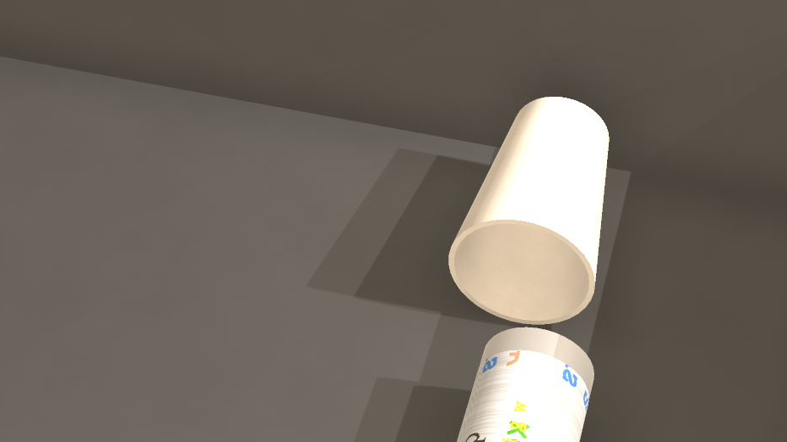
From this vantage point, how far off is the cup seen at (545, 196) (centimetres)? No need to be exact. Roughly 90 cm.
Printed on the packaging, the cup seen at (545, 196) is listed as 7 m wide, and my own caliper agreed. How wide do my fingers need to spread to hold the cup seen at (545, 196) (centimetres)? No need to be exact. It looks closer to 7 cm, so I'd double-check that 7 m.
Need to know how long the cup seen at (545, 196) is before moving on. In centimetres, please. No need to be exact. Roughly 12 cm.
